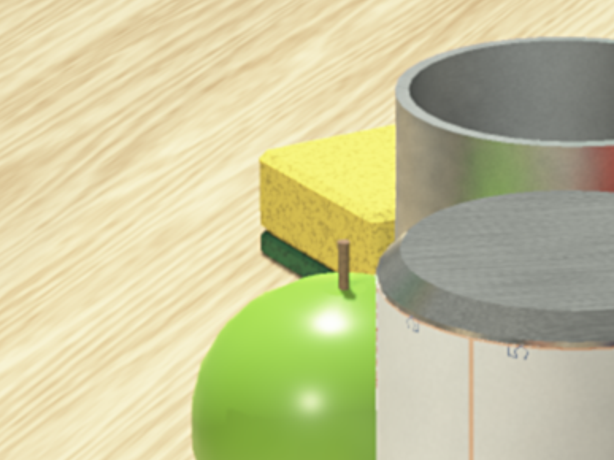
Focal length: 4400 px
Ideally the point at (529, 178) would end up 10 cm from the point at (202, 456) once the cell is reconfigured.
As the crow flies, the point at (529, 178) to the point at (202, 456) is 9 cm.
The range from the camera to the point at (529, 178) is 93 cm.
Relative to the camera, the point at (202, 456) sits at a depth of 90 cm.
